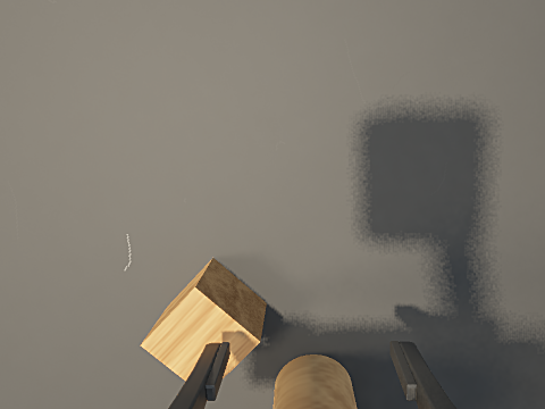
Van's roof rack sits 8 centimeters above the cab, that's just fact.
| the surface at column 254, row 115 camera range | 14 centimeters |
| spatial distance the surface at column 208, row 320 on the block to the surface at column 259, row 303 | 3 centimeters |
